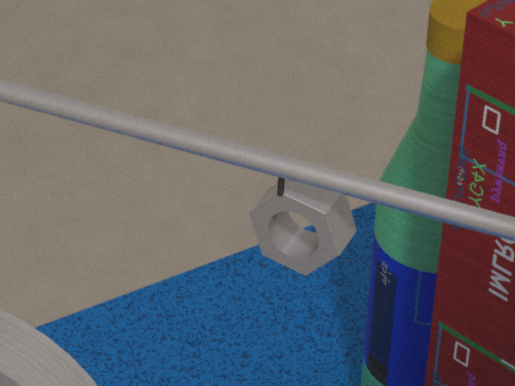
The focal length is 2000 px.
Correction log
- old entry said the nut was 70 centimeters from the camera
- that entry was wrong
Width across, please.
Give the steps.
Depth ≈ 58.6 cm
Edges: (257, 202), (345, 245)
Size in the image = √((345 - 257)² + (245 - 202)²) = 98 px
Real size = depth · size in the image / focal length = 58.6 · 98 / 2000 = 2.9 cm
